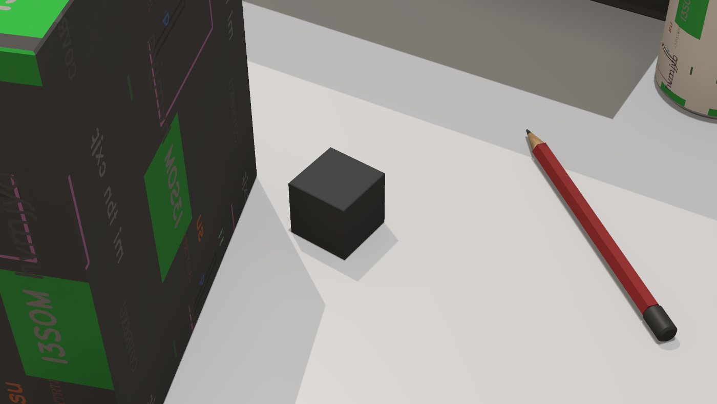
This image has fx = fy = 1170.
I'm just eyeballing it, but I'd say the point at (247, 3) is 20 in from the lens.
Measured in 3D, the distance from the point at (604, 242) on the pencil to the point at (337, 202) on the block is 4.9 in.
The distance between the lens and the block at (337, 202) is 20.4 in.
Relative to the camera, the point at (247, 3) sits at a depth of 27.2 in.
